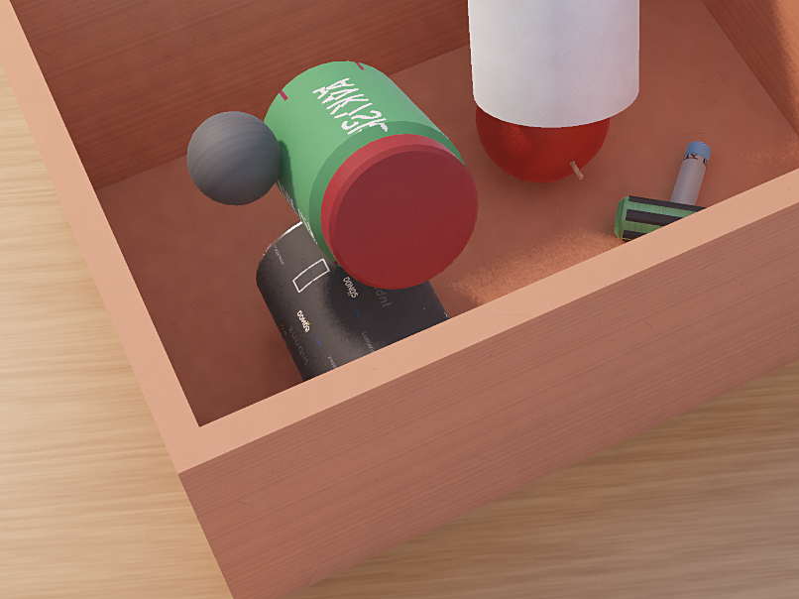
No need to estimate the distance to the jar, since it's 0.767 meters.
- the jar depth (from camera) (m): 0.767
